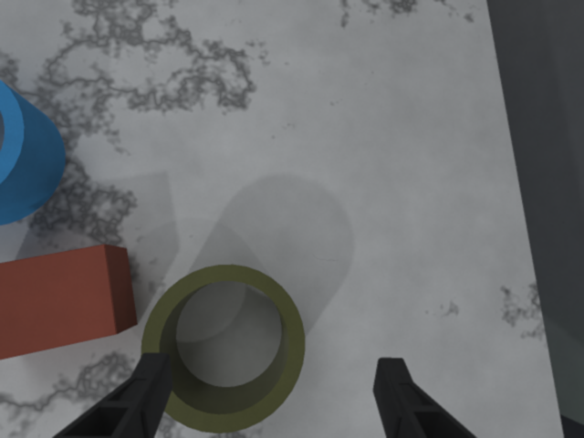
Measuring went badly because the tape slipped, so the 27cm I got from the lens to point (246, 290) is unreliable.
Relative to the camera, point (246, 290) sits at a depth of 25.7cm.
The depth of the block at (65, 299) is 20.4cm.
